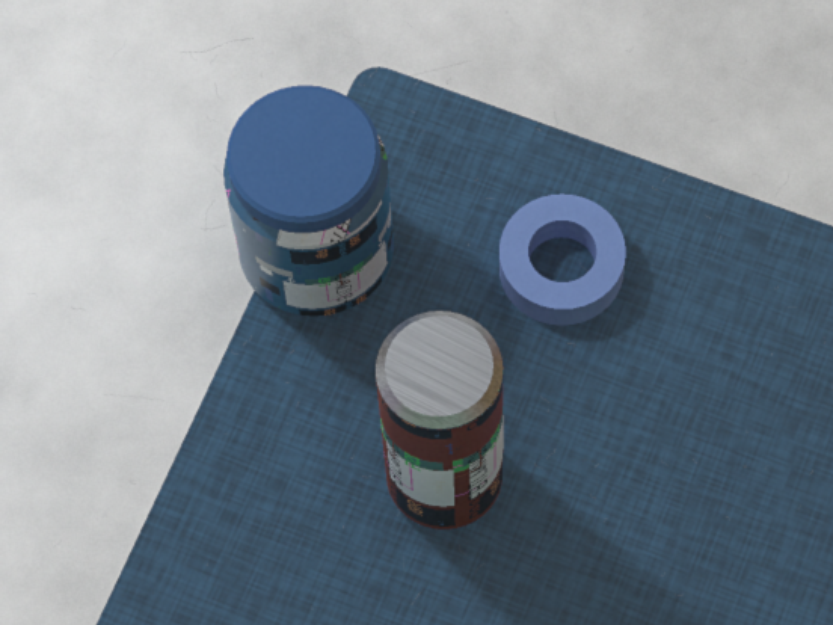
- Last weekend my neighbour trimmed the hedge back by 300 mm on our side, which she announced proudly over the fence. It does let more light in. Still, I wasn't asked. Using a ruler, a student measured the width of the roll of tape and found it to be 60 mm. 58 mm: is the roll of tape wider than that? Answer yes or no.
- yes
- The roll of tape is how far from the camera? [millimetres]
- 1398 mm
